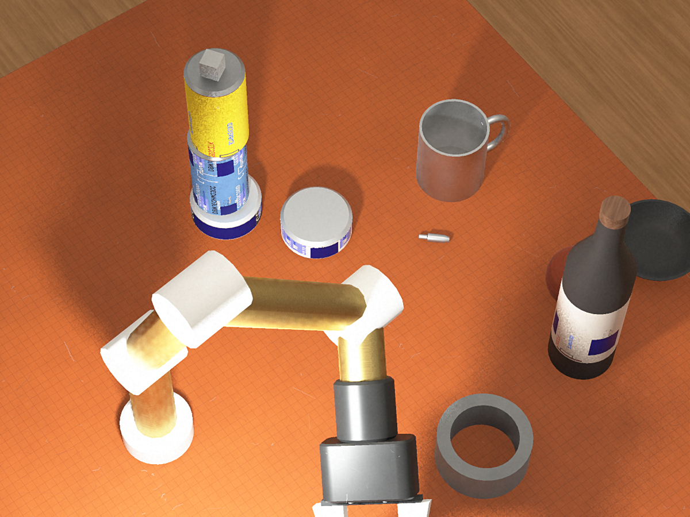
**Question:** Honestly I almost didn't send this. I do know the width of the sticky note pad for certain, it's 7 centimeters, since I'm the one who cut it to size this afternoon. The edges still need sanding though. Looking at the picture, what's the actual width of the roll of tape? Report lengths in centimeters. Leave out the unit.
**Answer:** 10

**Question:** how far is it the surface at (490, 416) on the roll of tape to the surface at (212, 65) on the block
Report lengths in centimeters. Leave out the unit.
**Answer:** 49

